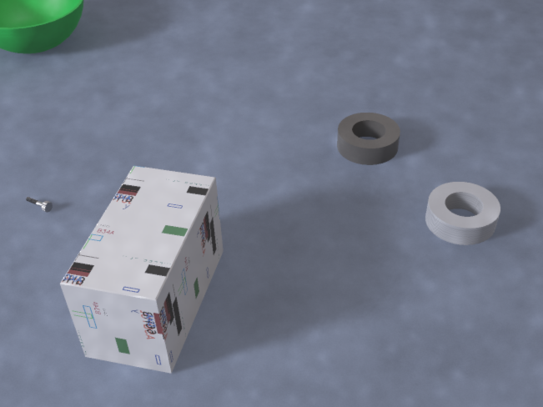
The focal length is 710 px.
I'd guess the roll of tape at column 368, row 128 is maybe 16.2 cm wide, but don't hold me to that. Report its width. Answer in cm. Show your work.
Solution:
Distance from the camera ≈ 66.2 cm
Edges: (337, 138), (399, 138)
Apparent size = 399 − 337 = 62 px
Physical size = distance from the camera × apparent size ÷ focal length = 66.2 × 62 ÷ 710 = 5.8 cm
